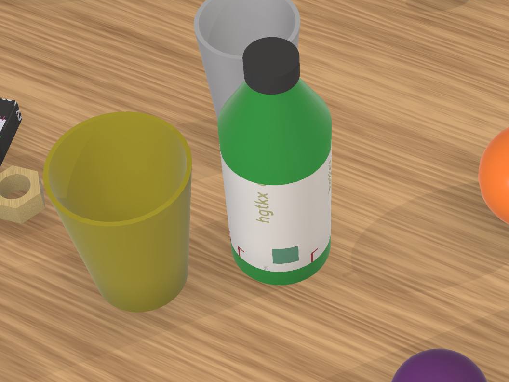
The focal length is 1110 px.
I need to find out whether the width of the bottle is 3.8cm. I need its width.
approx. 6.2cm
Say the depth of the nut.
approx. 72cm
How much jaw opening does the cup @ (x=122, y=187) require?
approx. 7.7cm
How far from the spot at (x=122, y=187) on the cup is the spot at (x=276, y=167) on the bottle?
approx. 12.5cm
